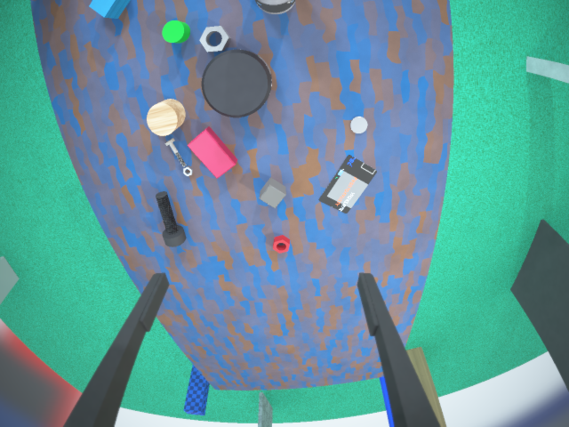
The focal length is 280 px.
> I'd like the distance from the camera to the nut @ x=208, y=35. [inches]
11.2 inches
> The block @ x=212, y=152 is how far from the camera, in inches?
14.1 inches
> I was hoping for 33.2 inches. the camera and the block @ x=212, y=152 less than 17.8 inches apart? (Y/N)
Y
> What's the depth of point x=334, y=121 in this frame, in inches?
14.1 inches
